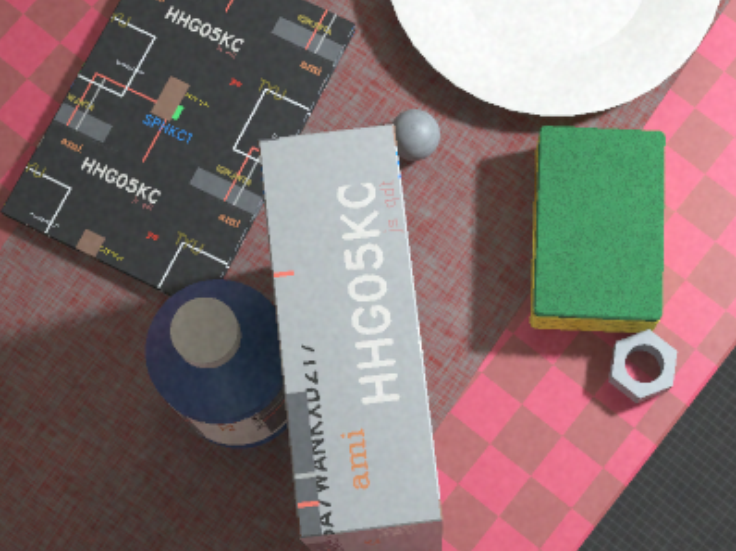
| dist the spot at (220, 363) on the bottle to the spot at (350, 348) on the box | 9.2 cm |
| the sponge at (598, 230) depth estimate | 85.8 cm |
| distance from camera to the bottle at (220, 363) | 74.9 cm |
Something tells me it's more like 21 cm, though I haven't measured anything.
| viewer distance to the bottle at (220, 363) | 74.9 cm |
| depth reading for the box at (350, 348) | 67.9 cm |
